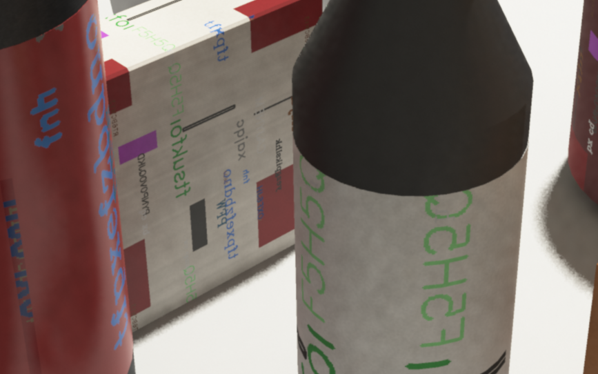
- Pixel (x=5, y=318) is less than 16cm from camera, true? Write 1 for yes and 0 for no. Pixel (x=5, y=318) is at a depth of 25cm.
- 0
